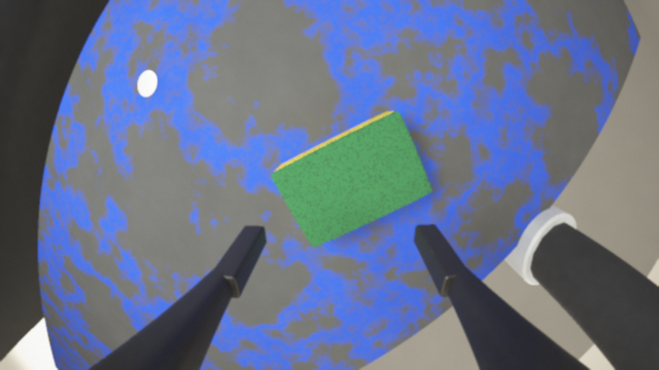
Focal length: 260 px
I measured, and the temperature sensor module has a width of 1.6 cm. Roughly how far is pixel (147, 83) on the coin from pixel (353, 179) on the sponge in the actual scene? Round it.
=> 20 cm
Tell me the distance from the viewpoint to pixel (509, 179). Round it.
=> 20 cm
